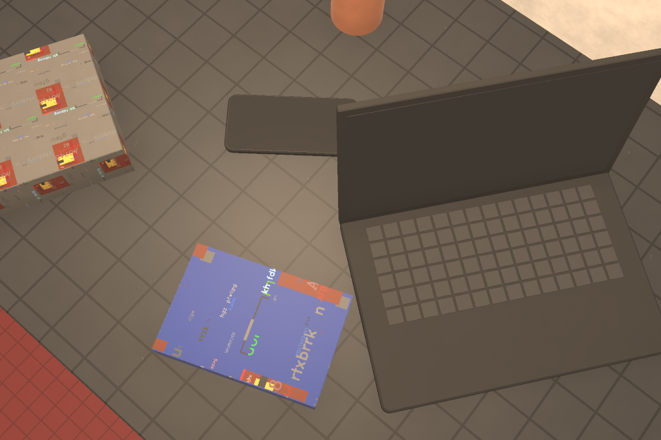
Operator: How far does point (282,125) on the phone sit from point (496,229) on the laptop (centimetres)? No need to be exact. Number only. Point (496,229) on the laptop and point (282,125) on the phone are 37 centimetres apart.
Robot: 37
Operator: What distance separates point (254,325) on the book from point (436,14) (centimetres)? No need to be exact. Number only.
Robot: 62
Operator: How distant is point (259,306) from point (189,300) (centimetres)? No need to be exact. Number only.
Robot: 10
